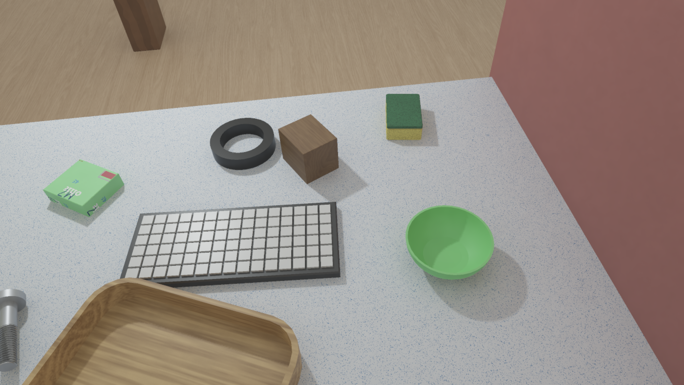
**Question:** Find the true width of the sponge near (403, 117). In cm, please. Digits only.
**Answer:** 6.2

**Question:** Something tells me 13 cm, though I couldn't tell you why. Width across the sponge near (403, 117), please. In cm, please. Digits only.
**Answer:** 6.2

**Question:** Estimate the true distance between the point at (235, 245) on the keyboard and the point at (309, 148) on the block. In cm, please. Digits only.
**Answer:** 18.5

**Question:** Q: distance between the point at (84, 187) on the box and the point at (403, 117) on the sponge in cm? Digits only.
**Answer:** 53.6

